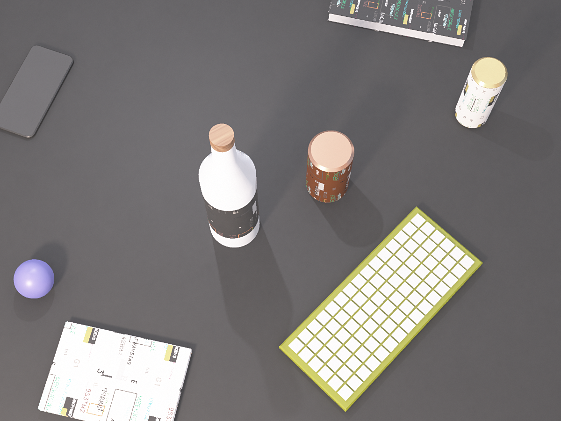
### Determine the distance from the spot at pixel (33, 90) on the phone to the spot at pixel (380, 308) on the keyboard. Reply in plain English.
The distance is about 655 mm.

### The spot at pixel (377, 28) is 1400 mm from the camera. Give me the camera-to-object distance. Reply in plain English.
It's 1400 mm away.

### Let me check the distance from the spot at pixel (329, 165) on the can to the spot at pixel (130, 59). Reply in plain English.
It comes to 423 mm.

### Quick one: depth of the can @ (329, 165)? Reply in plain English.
1179 mm from the camera.

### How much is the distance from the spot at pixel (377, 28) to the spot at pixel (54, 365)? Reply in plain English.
Straight line: 744 mm.

